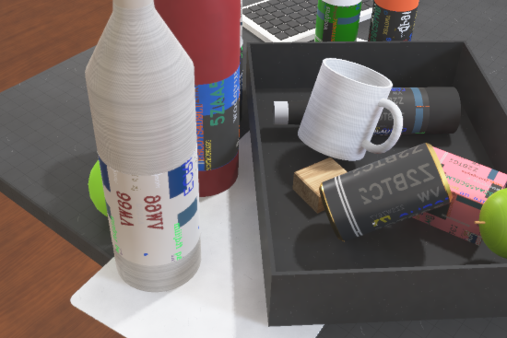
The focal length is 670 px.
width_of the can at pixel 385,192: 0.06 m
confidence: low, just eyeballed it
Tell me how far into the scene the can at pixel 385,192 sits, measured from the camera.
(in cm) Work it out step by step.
Real size ≈ 6.4 cm
Edge pixels: (373, 162), (396, 222)
Apparent size = √((396 − 373)² + (222 − 162)²) = 64 px
Depth = focal length × real size / apparent size = 670 × 6.4 / 64 = 67.0 cm
